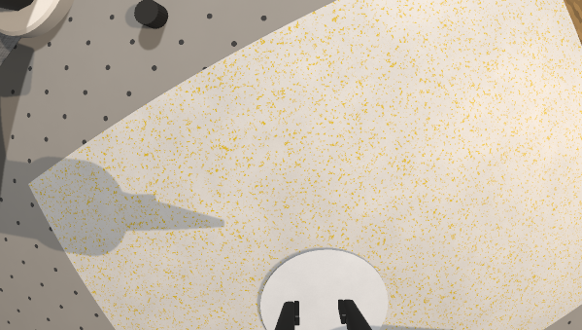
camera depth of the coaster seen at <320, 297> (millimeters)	282
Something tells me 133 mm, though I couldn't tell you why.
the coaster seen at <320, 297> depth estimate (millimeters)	282
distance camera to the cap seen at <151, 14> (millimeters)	235
